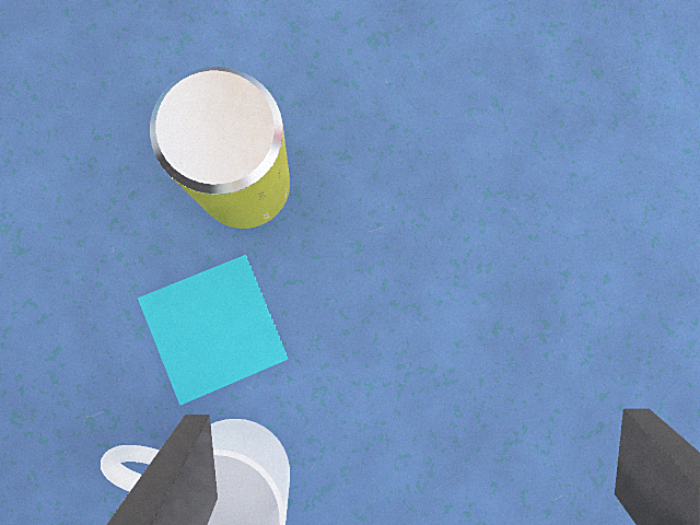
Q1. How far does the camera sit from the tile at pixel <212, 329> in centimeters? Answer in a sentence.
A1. The camera is separated from the tile at pixel <212, 329> by 37 centimetres.

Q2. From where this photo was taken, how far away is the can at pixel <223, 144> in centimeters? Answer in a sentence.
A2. The camera sees the can at pixel <223, 144> at a depth of 26 centimetres.

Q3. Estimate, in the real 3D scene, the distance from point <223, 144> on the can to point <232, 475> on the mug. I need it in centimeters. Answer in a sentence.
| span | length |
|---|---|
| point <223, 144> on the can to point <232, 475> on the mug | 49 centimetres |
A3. Taking depth into account, point <223, 144> on the can and point <232, 475> on the mug are 49 centimetres apart.

